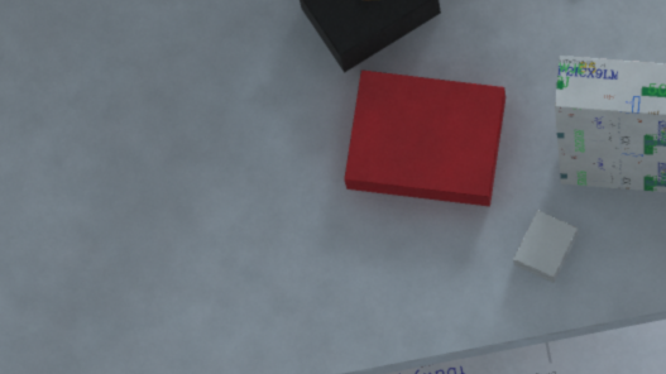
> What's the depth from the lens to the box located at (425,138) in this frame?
That's 13.6 feet.
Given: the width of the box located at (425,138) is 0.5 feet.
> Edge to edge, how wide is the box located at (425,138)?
No need to estimate: it's 0.5 feet.
